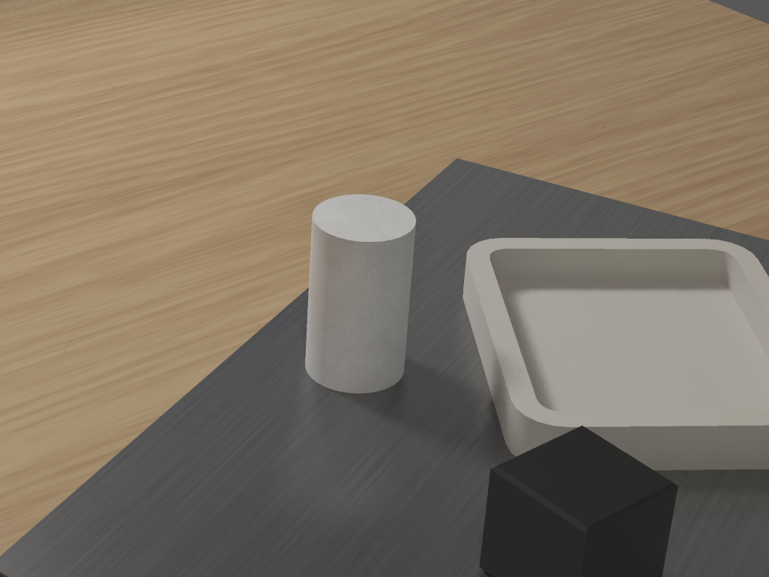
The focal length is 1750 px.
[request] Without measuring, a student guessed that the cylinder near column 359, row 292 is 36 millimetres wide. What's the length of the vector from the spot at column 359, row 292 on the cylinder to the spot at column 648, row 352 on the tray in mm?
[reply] 99 millimetres
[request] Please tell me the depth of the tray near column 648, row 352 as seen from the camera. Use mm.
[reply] 537 millimetres
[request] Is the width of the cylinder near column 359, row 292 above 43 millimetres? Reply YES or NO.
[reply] NO
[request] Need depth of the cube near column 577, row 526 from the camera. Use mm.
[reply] 410 millimetres
